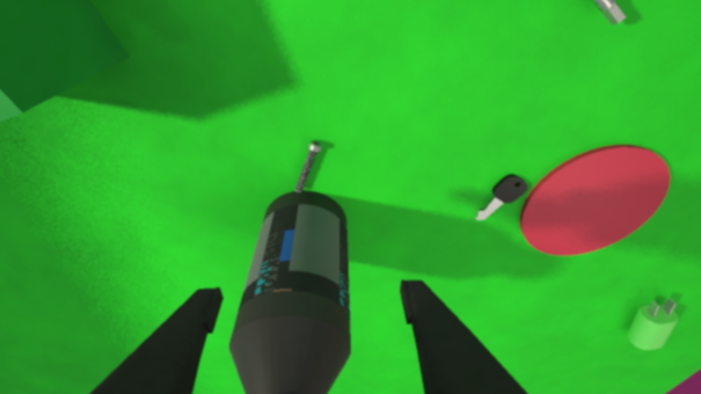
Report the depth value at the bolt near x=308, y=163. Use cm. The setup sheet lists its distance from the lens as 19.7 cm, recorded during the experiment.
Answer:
I'll go with the given 19.7 centimeters.
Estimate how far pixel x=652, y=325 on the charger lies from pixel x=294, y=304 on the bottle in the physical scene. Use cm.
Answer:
32.7 centimeters
